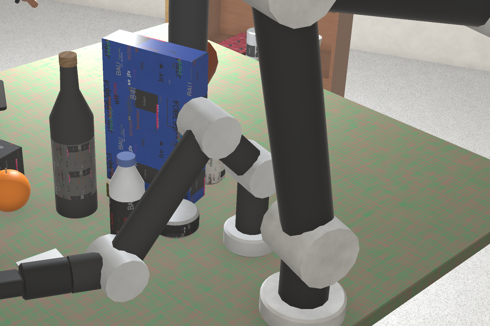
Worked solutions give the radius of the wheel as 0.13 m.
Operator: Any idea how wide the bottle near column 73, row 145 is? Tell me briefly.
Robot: roughly 0.07 m
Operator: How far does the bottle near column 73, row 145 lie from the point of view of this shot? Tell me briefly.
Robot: 1.46 m from the camera.
